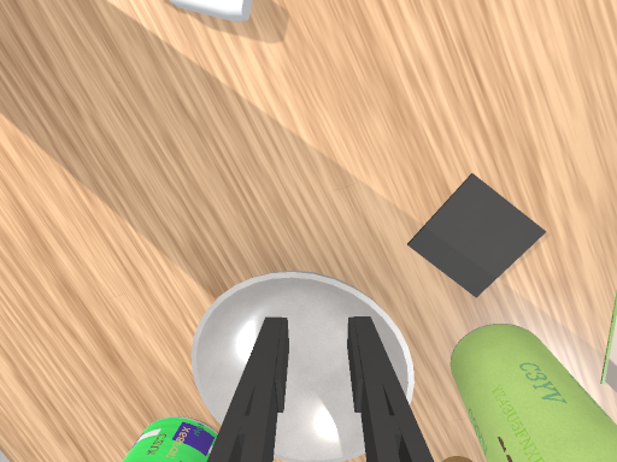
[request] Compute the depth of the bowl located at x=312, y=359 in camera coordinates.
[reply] 214 mm
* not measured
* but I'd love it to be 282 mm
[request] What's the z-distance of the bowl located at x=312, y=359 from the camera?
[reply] 214 mm
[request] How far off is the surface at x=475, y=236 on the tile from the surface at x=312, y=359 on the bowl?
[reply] 121 mm
